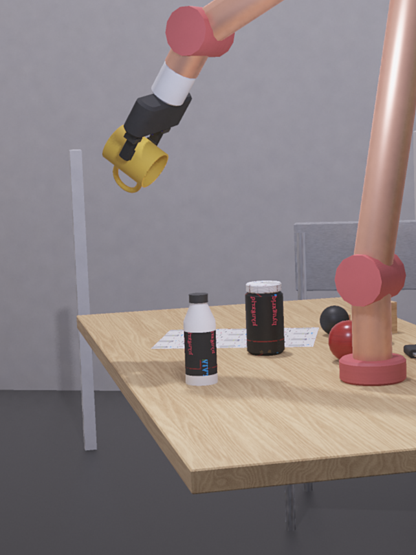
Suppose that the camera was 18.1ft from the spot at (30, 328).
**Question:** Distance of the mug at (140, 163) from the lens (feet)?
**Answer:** Roughly 6.7ft

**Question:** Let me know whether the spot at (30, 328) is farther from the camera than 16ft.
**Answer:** Yep

